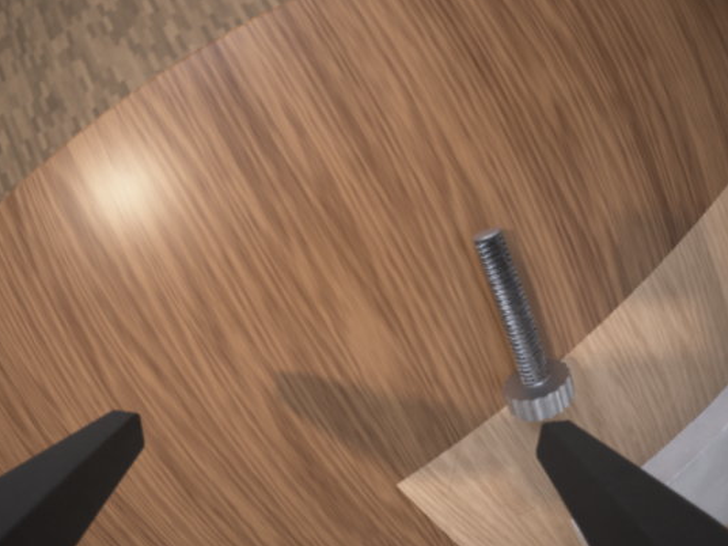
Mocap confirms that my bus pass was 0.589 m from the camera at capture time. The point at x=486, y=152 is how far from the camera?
0.159 m
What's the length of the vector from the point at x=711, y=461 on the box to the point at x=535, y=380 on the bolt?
0.148 m
